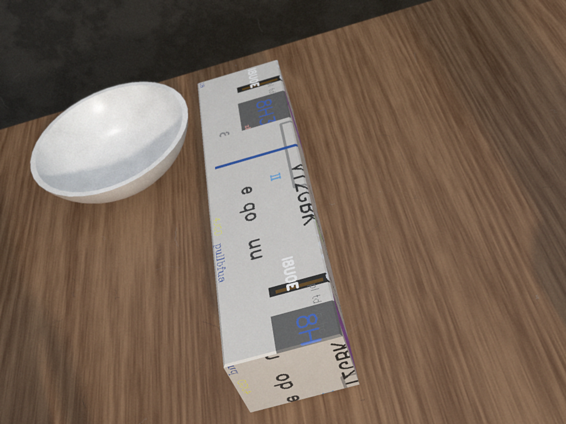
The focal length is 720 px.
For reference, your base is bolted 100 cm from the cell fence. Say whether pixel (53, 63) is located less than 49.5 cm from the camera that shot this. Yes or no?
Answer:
No
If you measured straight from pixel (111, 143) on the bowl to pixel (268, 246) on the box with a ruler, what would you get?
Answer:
17.1 cm
